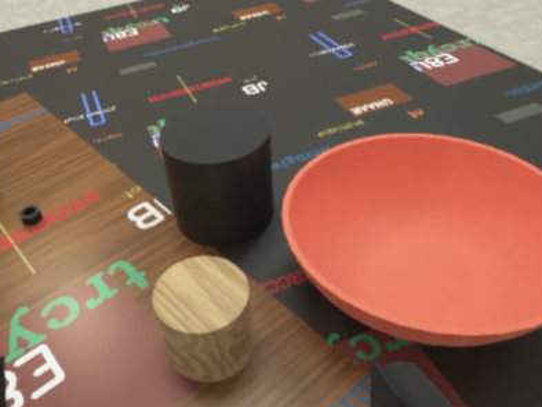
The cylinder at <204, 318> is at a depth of 201 mm.
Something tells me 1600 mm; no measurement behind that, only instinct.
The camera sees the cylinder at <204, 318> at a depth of 201 mm.
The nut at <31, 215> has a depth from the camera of 299 mm.
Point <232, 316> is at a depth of 202 mm.
